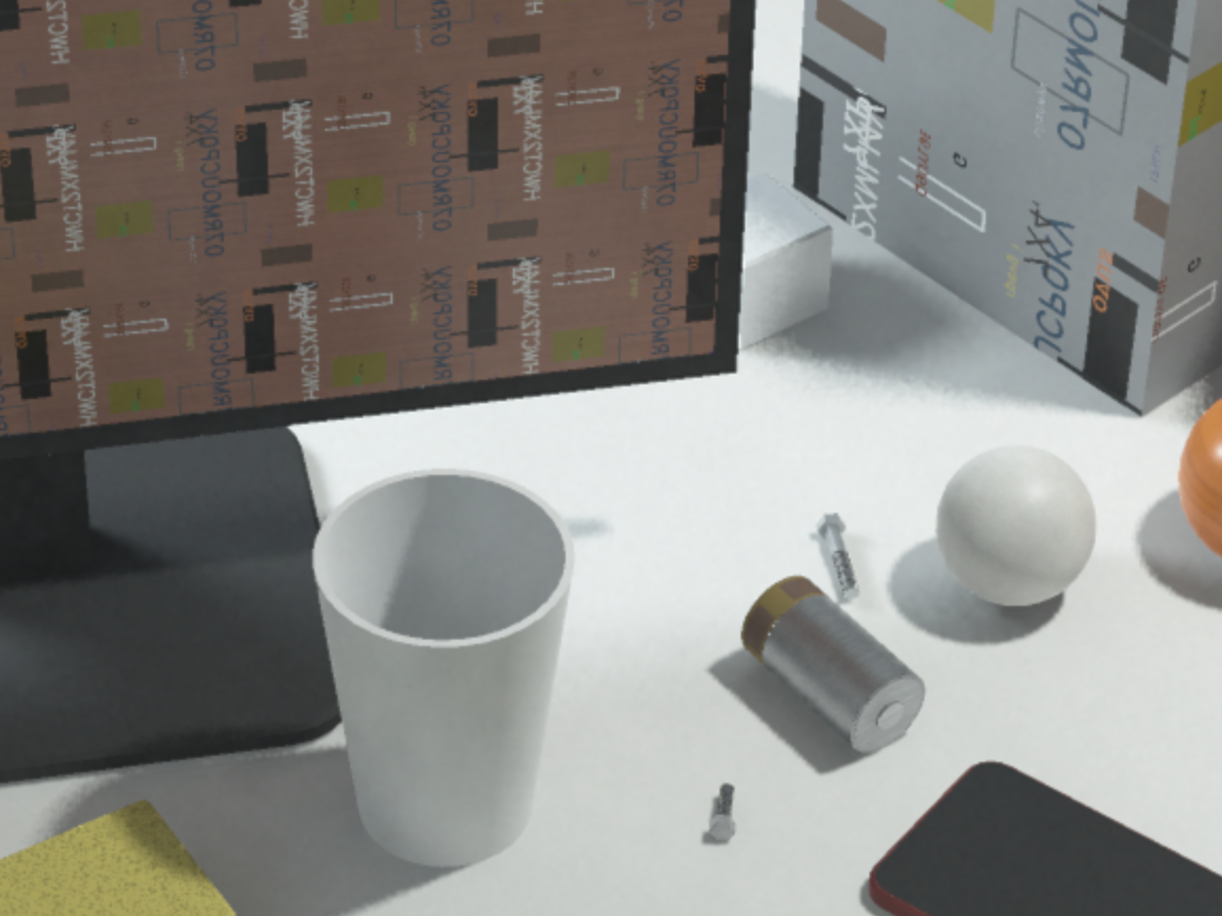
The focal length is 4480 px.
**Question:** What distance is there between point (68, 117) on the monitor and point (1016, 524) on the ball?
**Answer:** Measured in 3D, the distance from point (68, 117) on the monitor to point (1016, 524) on the ball is 0.36 m.

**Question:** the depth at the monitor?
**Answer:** Along the camera's viewing axis, the monitor is 1.43 m out.

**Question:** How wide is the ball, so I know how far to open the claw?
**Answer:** Edge to edge, the ball spans 0.06 m.

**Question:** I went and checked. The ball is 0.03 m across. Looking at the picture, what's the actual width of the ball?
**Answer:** The ball has a width of 0.03 m.

